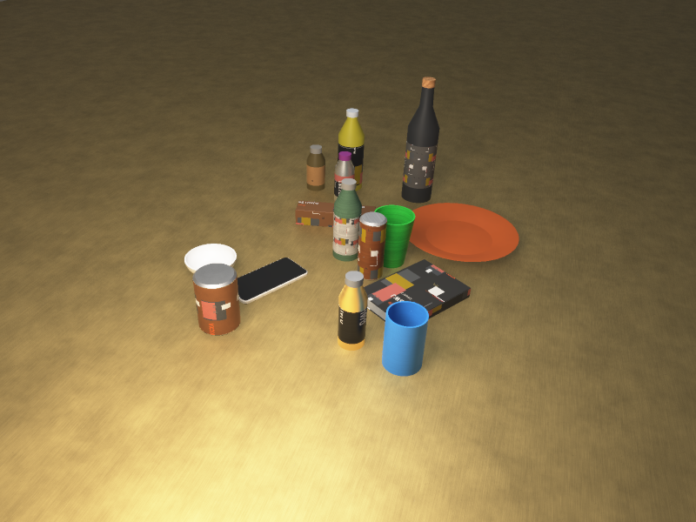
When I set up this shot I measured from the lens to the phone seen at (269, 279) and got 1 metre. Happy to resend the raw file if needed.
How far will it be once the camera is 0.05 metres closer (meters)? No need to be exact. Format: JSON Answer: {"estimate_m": 0.95}
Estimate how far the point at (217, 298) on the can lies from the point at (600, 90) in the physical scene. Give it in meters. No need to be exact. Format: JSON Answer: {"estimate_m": 1.7}
